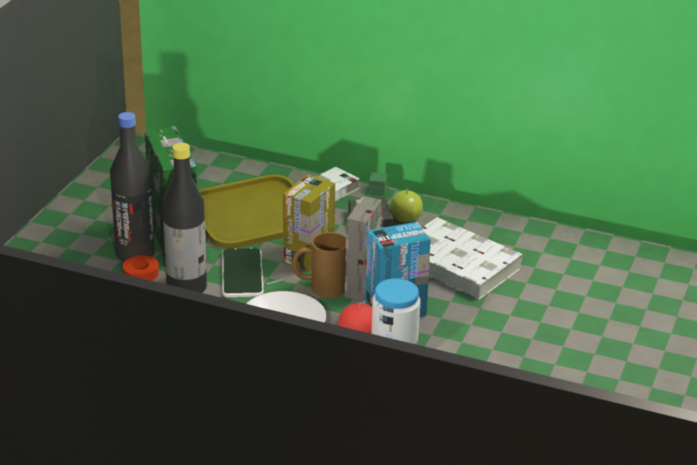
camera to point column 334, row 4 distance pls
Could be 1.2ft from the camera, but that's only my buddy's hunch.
10.8ft
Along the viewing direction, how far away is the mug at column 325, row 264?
9.5ft
